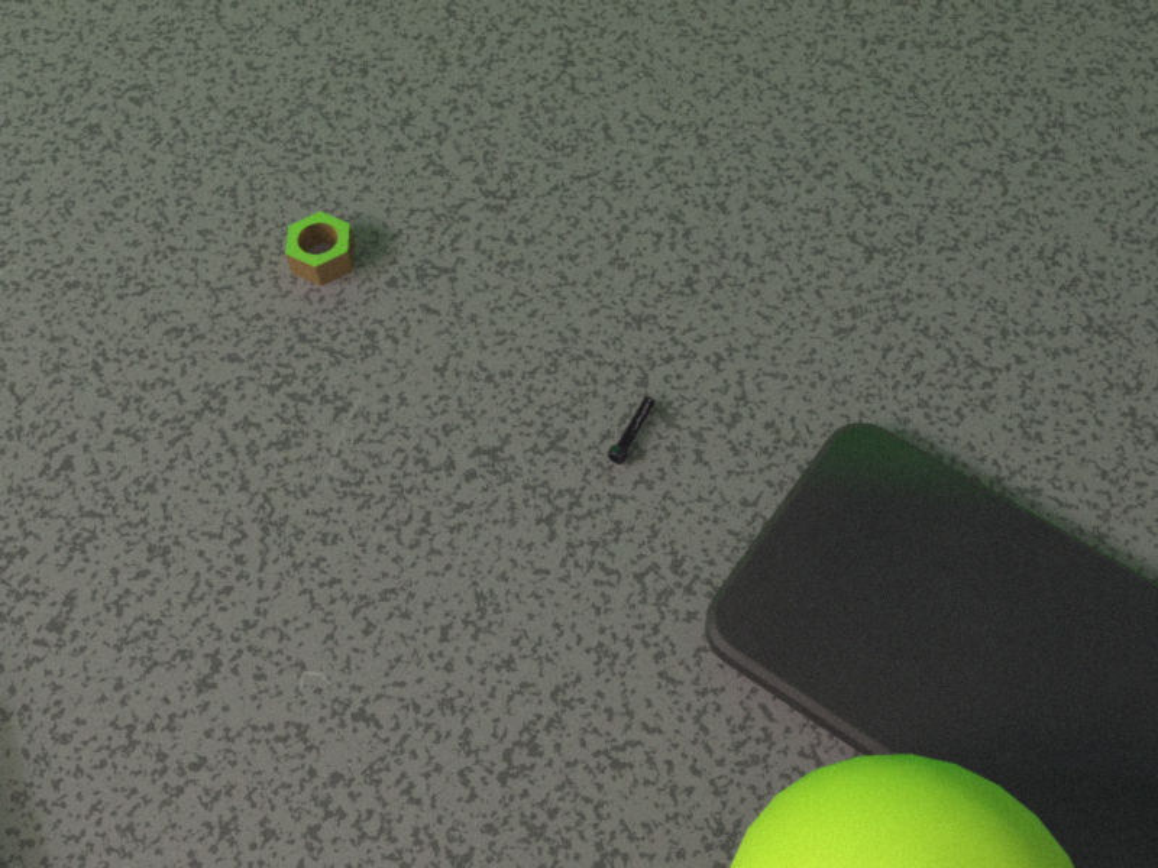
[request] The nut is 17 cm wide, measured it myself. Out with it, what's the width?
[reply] 17 cm can't be right. It looks like about 17 mm.
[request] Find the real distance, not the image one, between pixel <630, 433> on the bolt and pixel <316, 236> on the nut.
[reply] 102 mm
